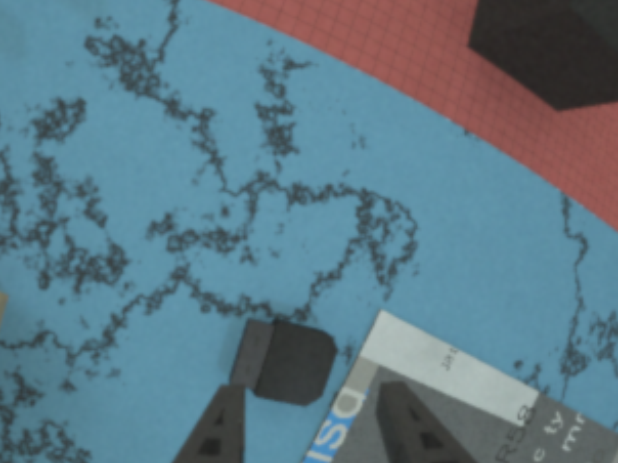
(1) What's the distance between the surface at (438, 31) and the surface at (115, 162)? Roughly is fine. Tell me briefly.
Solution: Close to 131 centimeters.
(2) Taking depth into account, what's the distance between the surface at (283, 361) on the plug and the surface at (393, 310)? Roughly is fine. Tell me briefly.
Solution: Around 5 centimeters.
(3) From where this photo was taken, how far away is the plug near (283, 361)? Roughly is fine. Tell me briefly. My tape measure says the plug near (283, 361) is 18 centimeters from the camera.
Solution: 18 centimeters from the camera.
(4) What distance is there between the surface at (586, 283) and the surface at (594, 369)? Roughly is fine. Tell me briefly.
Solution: Straight line: 6 centimeters.
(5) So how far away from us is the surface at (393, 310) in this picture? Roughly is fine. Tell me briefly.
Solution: Depth: 20 centimeters.
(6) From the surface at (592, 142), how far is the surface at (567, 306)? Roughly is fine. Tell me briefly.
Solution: Straight line: 154 centimeters.
